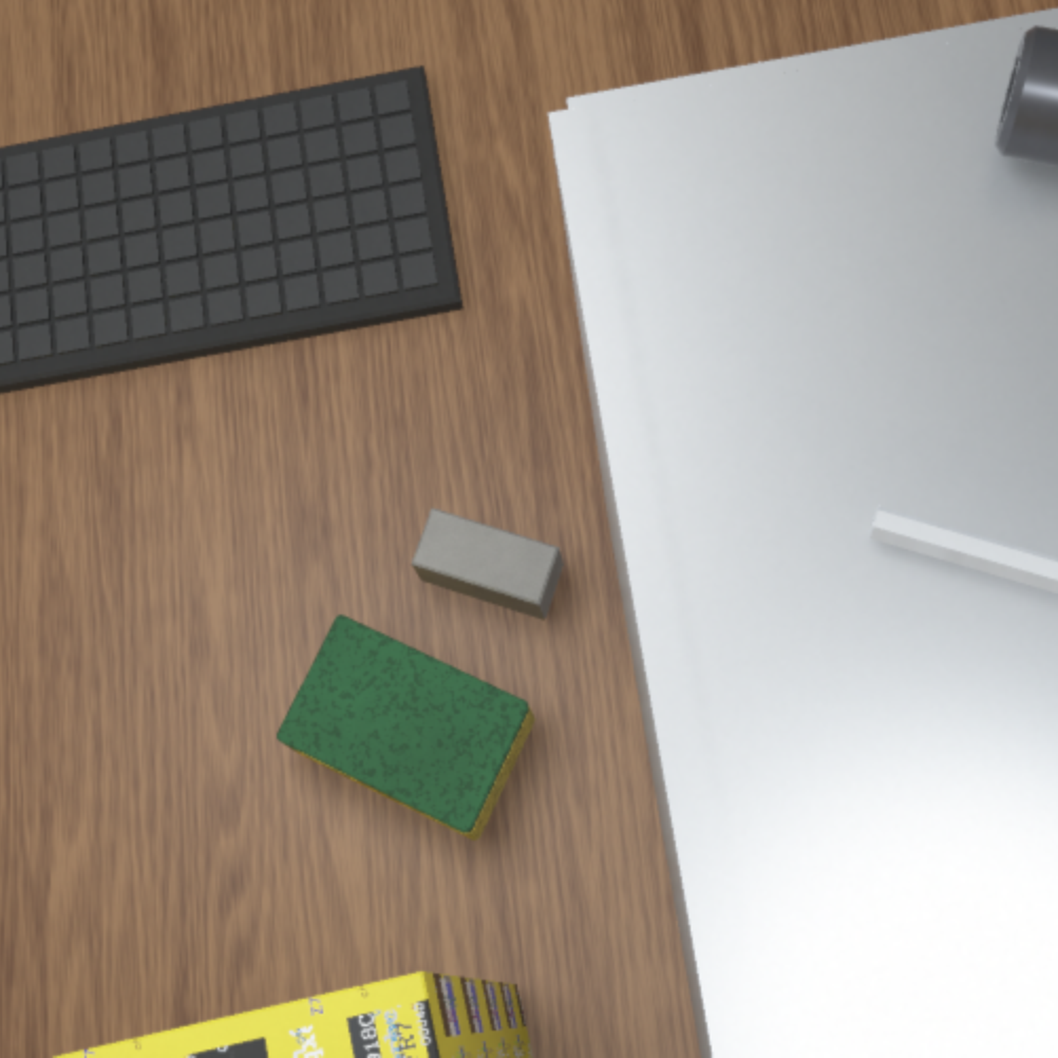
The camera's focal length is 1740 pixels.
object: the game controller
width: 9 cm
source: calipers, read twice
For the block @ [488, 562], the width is 3 cm.
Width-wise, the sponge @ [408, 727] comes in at 6 cm.
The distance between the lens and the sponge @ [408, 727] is 74 cm.
